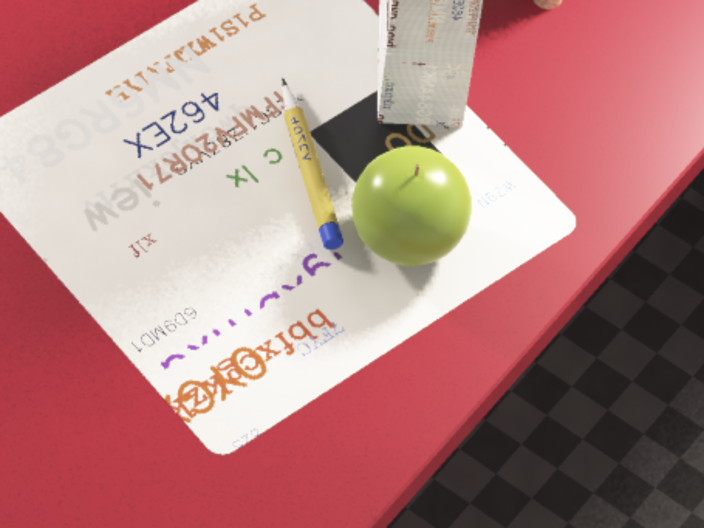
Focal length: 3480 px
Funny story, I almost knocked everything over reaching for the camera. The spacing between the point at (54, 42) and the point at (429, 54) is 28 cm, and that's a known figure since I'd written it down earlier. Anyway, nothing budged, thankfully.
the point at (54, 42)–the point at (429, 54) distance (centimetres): 28
